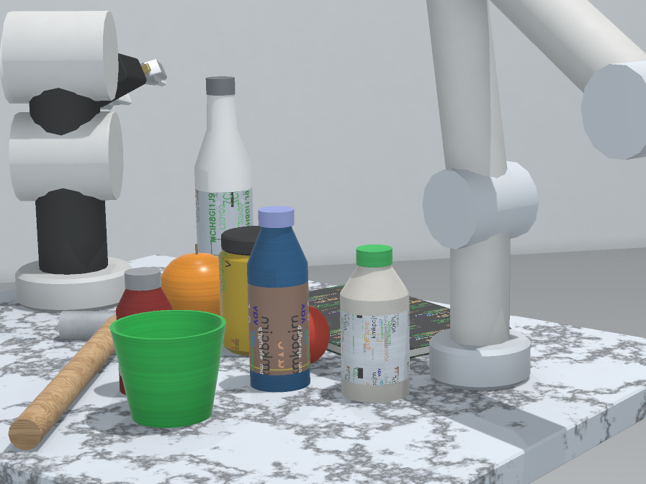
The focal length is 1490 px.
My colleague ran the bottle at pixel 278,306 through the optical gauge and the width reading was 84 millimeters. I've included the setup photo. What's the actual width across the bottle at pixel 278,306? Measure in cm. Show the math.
Actual size = 8.4 cm (from the question)
Answer: 8.4 cm
